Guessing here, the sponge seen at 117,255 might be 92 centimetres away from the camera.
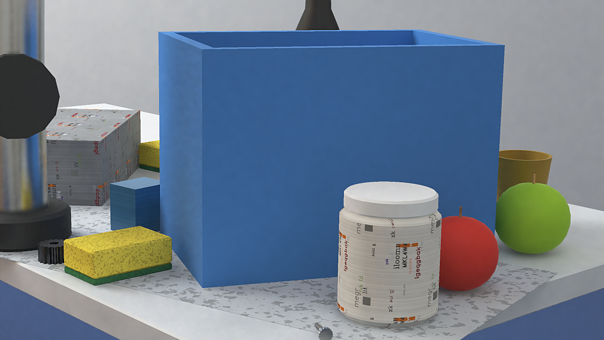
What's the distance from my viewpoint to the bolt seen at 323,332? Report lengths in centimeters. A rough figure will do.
It's about 87 centimetres away.
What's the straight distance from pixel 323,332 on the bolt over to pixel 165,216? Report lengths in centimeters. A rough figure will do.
Just about 34 centimetres.
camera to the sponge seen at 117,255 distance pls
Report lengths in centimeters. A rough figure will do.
102 centimetres, roughly.
